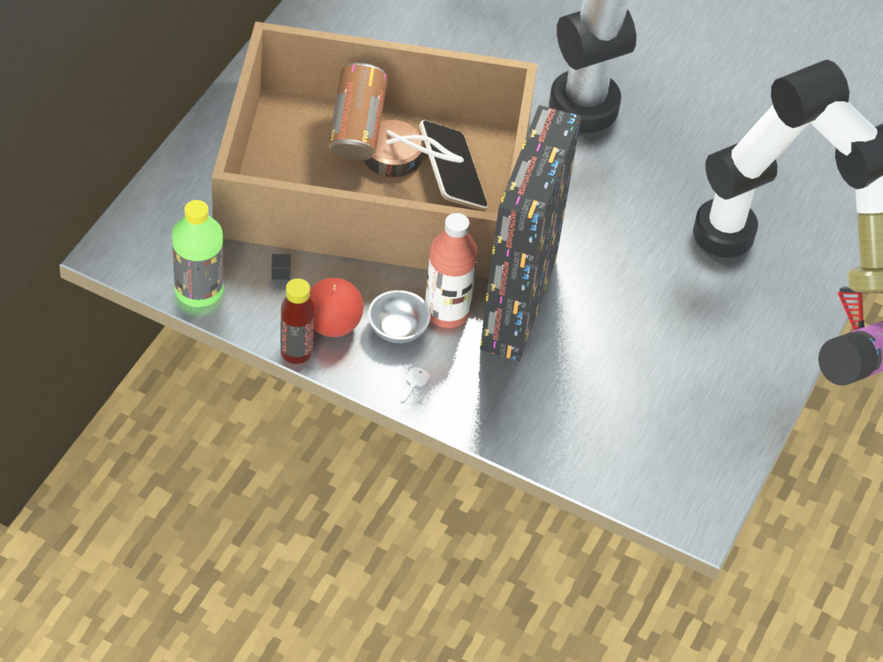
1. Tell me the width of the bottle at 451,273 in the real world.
The physical width of the bottle at 451,273 comes out to 0.06 meters.
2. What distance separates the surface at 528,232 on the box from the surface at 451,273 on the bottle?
The distance from the surface at 528,232 on the box to the surface at 451,273 on the bottle is 0.17 meters.
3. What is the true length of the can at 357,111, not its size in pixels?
The span of the can at 357,111 along its longest direction is 0.13 meters.
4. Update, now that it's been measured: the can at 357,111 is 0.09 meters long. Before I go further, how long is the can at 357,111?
Along its longest axis, the can at 357,111 measures 0.09 meters.
